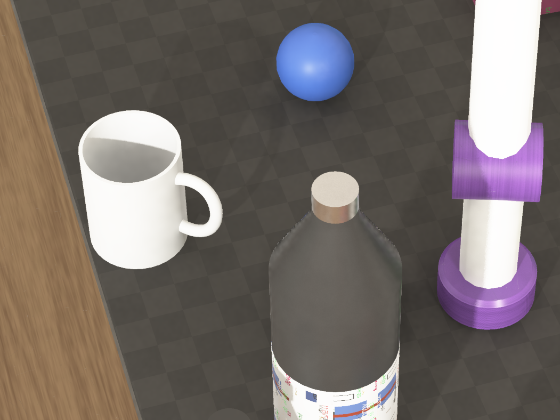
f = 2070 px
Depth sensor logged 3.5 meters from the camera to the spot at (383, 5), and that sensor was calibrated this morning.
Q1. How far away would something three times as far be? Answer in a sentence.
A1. That would be 10.5 meters.

